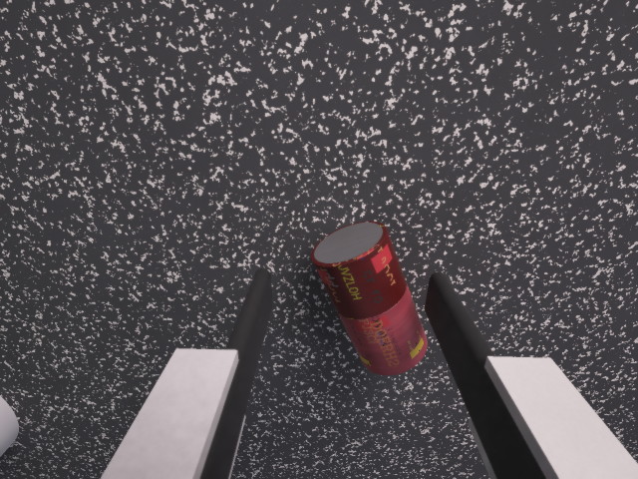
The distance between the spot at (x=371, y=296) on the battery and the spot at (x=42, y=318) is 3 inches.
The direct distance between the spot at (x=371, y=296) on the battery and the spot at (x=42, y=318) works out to 3 inches.
